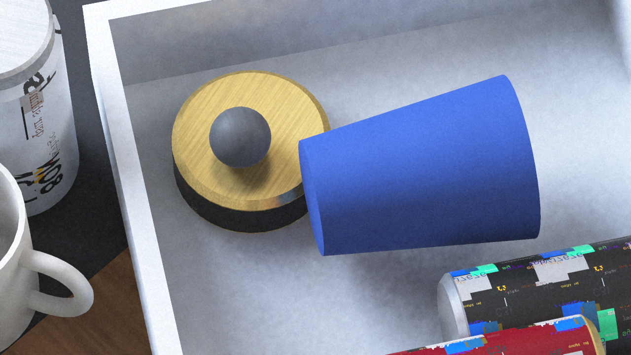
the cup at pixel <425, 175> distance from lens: 1.34 m
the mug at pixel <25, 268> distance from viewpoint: 1.35 m
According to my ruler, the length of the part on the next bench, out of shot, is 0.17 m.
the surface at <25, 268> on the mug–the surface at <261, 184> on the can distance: 0.14 m
